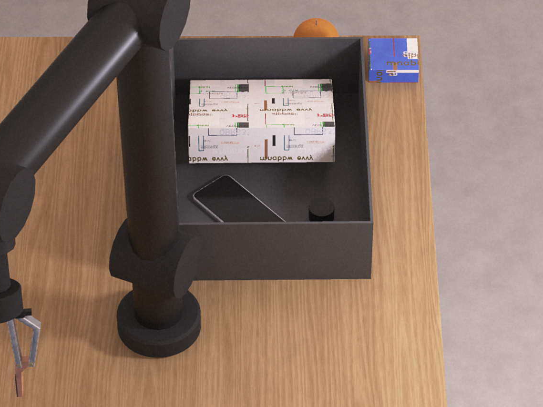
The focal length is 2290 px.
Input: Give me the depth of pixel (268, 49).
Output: Roughly 3.58 meters from the viewpoint.
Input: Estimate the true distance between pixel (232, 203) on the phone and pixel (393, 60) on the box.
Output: Close to 0.39 meters.
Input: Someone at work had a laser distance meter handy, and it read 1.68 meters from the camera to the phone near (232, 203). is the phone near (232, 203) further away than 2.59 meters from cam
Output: no
